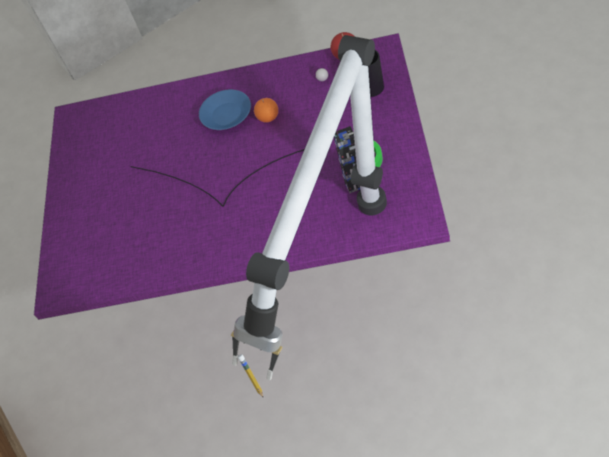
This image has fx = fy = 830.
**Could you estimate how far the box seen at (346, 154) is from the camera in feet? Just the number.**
6.2

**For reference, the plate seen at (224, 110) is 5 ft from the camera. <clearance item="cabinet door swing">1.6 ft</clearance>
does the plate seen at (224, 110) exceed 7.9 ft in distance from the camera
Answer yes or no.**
no

